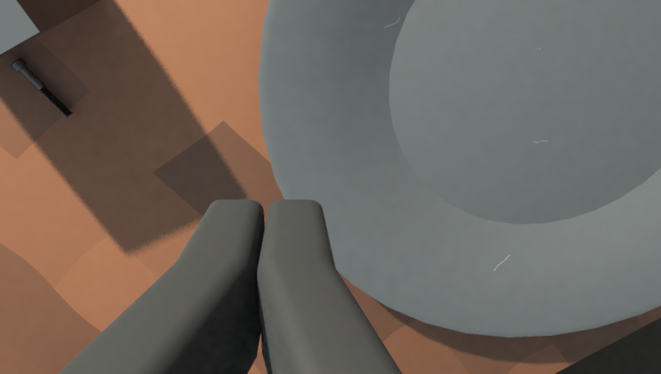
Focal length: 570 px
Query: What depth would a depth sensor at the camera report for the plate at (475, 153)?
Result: Approximately 0.212 metres
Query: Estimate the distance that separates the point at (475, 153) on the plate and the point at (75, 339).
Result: Approximately 0.19 metres
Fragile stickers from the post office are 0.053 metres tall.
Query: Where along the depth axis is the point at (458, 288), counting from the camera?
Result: Approximately 0.227 metres
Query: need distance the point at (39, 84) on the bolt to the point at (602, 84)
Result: Approximately 0.197 metres
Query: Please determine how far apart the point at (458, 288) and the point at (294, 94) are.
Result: Approximately 0.104 metres
